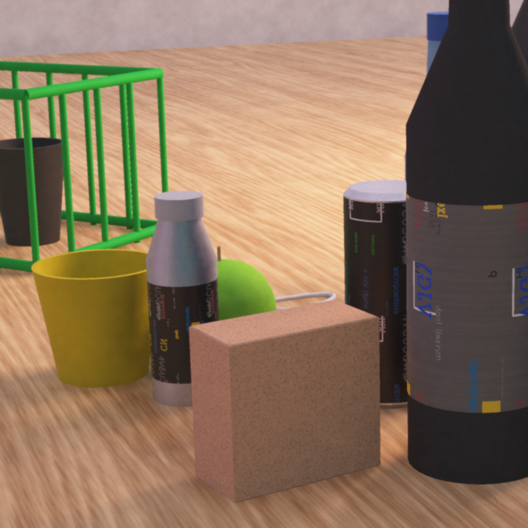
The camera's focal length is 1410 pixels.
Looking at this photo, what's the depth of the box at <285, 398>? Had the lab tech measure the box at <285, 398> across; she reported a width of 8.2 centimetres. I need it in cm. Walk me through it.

Physical span = 8.2 cm (as stated)
Edge pixels: (192, 405), (379, 397)
Span in the image = sqrt((379 - 192)**2 + (405 - 397)**2) = 187 px
Depth = focal length * physical span / span in the image = 1410 * 8.2 / 187 = 61.8 cm
